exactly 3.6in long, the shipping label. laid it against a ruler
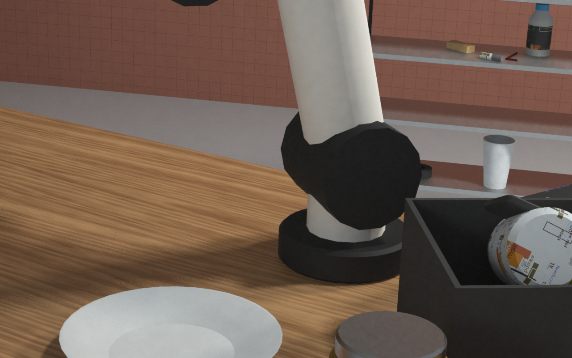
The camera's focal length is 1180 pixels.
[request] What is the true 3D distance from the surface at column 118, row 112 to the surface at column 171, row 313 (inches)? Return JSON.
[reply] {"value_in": 126.1}
